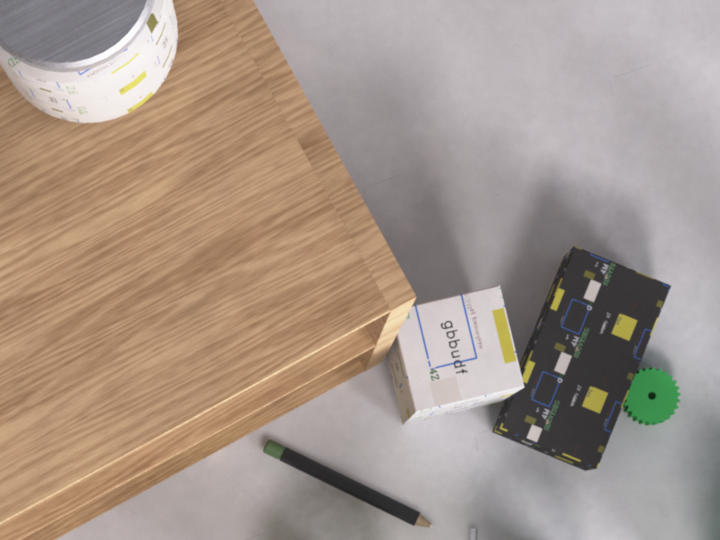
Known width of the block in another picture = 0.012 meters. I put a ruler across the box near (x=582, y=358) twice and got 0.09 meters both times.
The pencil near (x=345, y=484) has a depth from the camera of 2.32 meters.
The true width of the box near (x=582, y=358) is 0.09 meters.
